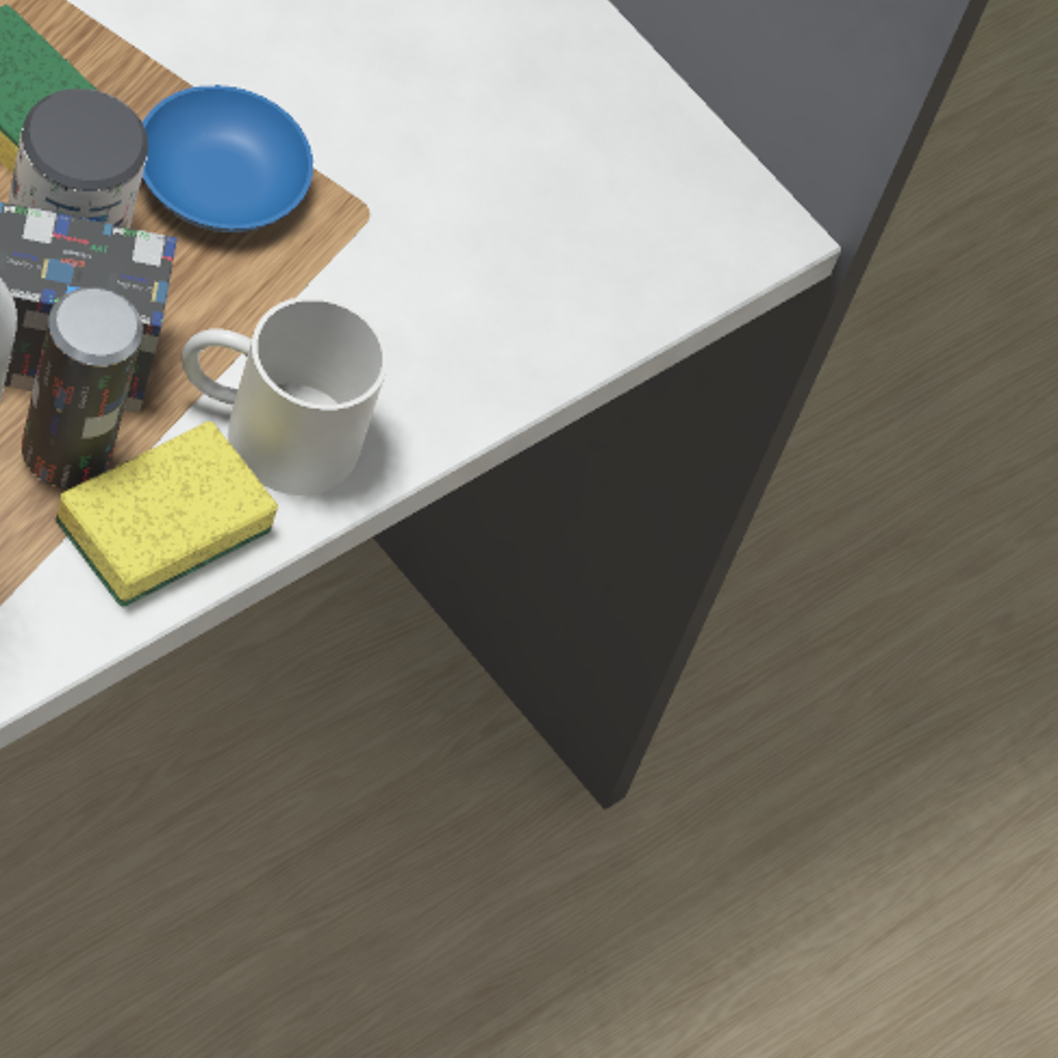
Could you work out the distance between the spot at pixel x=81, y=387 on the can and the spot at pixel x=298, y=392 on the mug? approximately 0.2 m
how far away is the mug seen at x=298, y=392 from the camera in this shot approximately 2.8 m
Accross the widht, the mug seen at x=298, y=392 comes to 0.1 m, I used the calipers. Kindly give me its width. 0.1 m
